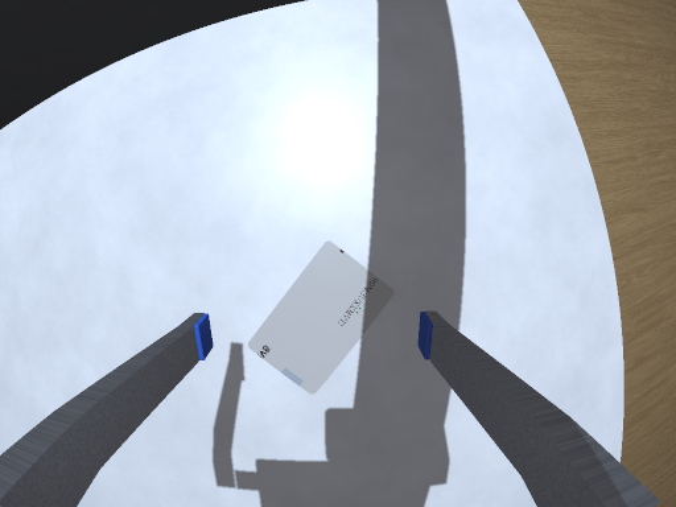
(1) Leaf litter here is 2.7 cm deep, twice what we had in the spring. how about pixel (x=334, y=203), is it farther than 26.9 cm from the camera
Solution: no
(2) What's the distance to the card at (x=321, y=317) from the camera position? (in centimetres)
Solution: 21.6 cm.
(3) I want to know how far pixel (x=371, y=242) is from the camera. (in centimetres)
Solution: The camera is 21.9 cm from pixel (x=371, y=242).
